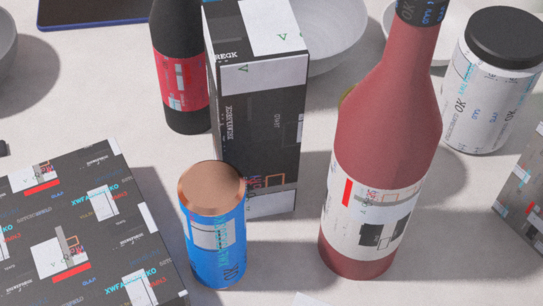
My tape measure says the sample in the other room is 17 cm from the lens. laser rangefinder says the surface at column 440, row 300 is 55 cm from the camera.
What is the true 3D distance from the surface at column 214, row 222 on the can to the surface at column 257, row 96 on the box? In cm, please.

roughly 10.3 centimeters

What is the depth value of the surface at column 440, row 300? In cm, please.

55 centimeters

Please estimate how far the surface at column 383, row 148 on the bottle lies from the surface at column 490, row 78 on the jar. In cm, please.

roughly 21.6 centimeters

